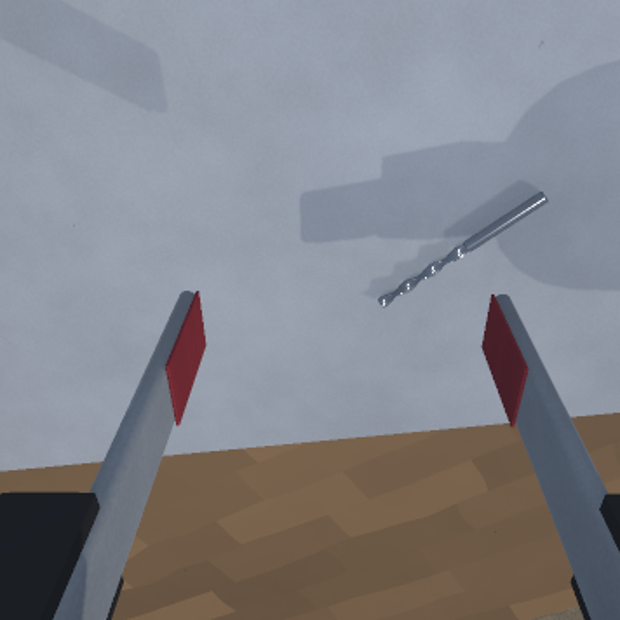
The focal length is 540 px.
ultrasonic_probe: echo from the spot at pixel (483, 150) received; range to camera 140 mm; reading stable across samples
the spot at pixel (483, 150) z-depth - 140 mm
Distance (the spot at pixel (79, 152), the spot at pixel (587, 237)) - 146 mm
